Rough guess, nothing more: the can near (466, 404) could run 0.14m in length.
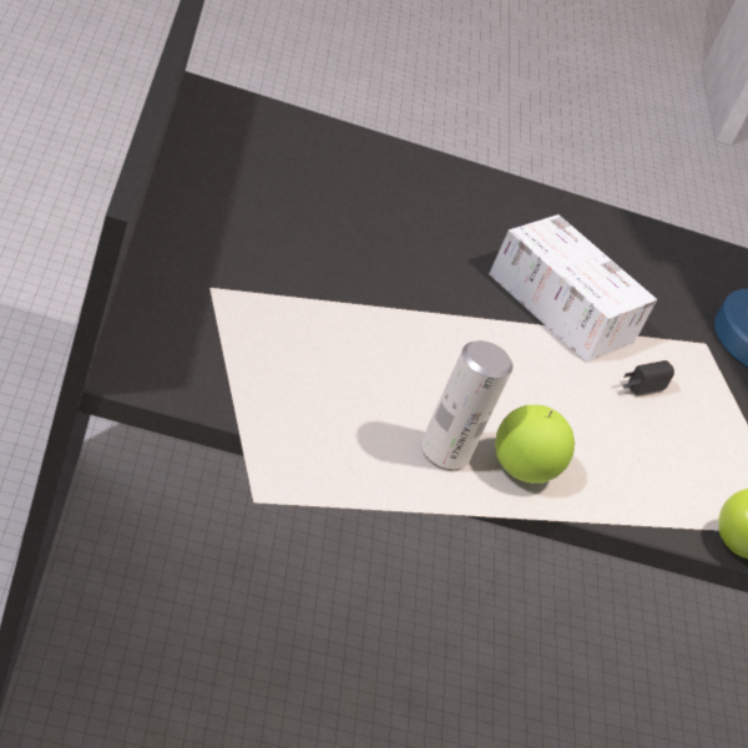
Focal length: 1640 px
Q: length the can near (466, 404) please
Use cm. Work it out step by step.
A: Depth ≈ 161.7 cm
Opposite edges: (437, 465), (494, 344)
Apparent size = √((494 − 437)² + (465 − 344)²) = 134 px
Real size = depth × apparent size ÷ focal length = 161.7 × 134 ÷ 1640 = 13.2 cm
